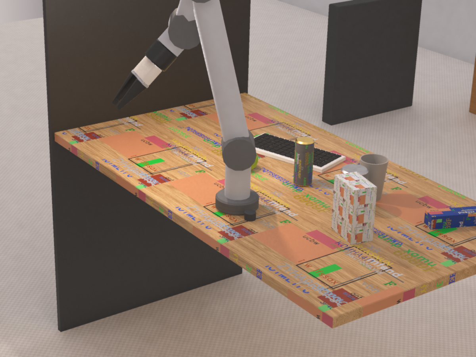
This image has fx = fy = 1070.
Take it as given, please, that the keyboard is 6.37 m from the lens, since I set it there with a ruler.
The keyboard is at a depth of 6.37 m.
